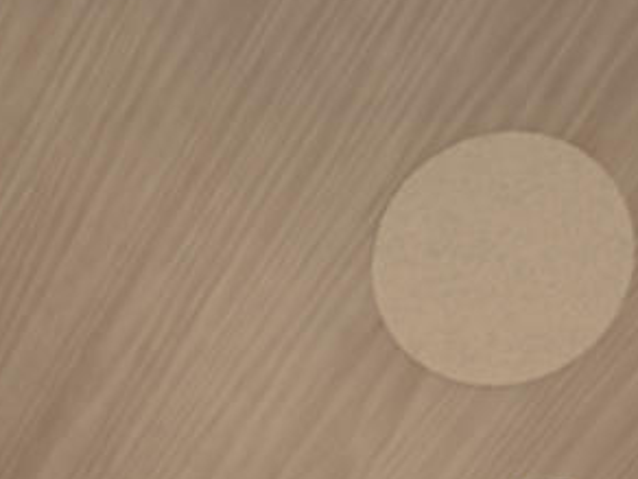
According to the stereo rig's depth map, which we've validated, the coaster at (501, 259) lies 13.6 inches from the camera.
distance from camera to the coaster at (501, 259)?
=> The stated value is 13.6 inches.
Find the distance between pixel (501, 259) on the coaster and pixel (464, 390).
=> It comes to 2.7 inches.
